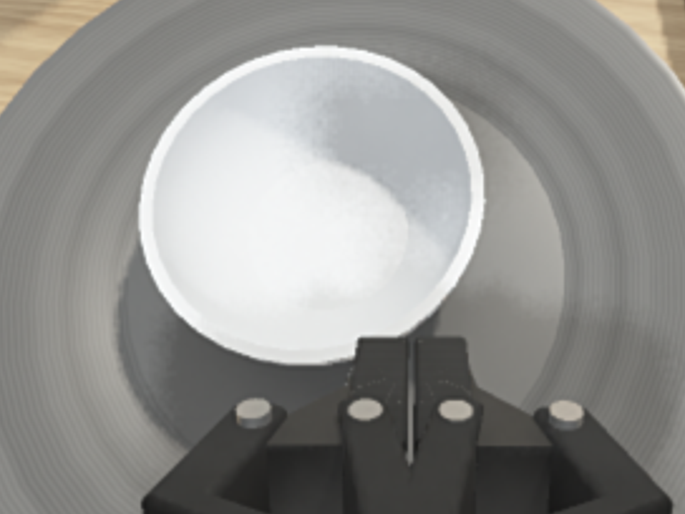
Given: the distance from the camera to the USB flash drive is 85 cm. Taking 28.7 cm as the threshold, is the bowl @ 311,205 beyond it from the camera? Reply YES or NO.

NO

